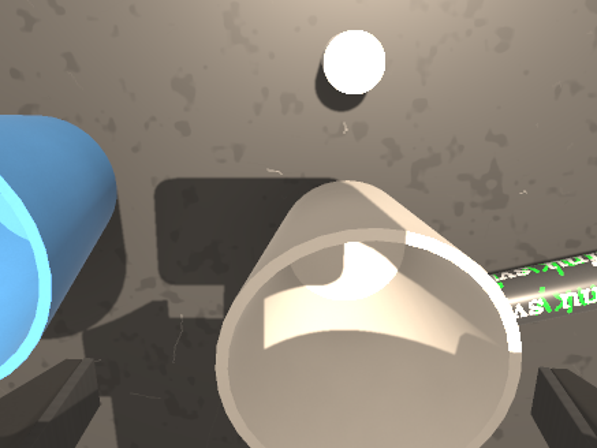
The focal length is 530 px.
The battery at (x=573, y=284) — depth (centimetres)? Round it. approximately 19 centimeters
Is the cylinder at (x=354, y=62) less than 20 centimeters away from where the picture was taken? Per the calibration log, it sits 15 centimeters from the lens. yes
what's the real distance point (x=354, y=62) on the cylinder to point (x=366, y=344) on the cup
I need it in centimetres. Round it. approximately 9 centimeters
